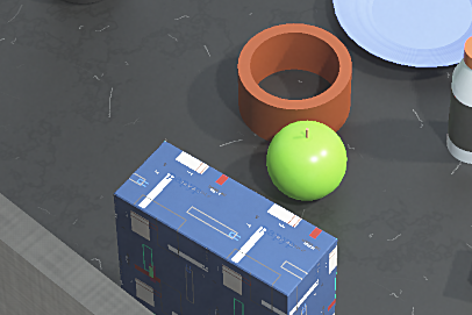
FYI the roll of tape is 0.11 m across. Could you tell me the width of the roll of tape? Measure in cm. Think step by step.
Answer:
True size = 11.0 cm (from the question)
So the width is 11.0 cm.
